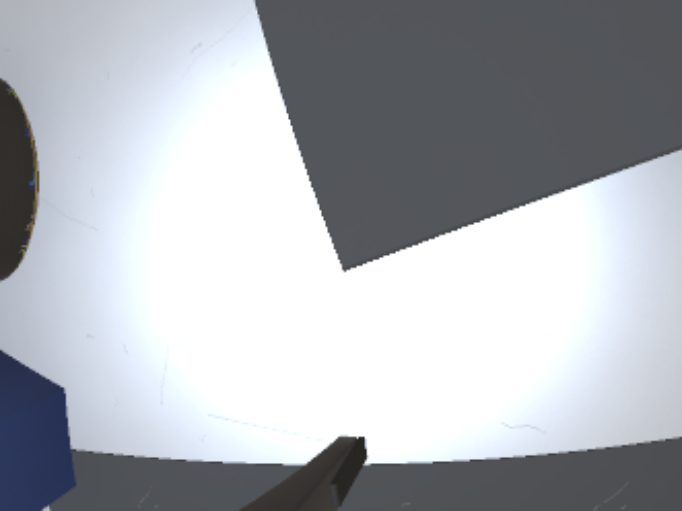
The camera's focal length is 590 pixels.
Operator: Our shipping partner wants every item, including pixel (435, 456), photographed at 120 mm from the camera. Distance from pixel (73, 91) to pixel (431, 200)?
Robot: 137 mm
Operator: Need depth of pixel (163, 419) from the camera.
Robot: 185 mm
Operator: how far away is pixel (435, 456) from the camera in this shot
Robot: 151 mm
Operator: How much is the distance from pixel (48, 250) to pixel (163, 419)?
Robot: 69 mm
